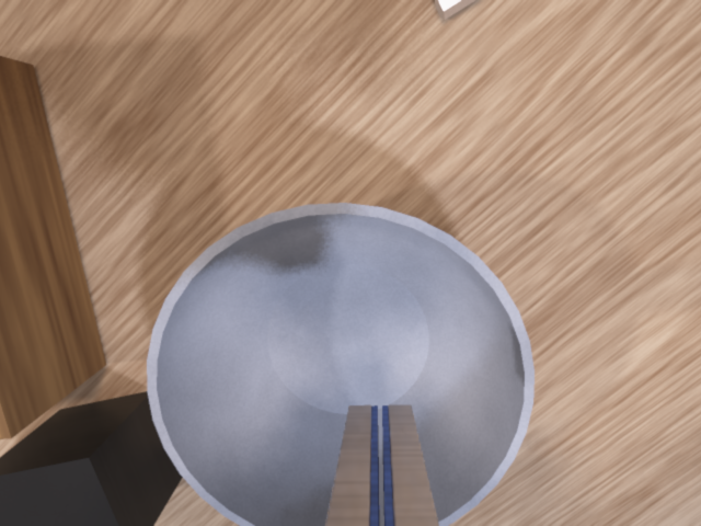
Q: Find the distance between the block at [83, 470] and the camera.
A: About 14.6 centimetres
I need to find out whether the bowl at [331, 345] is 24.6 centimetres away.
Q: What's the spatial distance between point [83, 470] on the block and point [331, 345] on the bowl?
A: About 9.2 centimetres
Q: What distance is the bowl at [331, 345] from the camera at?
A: About 17.3 centimetres
